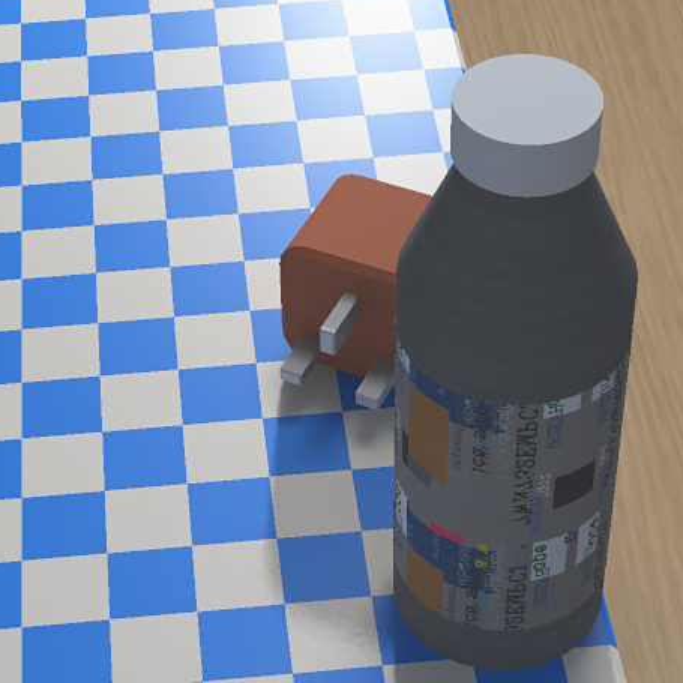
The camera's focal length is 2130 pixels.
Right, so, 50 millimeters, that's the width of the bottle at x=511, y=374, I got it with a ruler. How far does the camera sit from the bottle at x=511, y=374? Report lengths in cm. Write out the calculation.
Real size = 5.0 cm (your figure)
Endpoints: (395, 359), (628, 365)
Size in the image = sqrt((628 - 395)^2 + (365 - 359)^2) = 233 px
Depth = focal length * real size / size in the image = 2130 * 5.0 / 233 = 45.7 cm
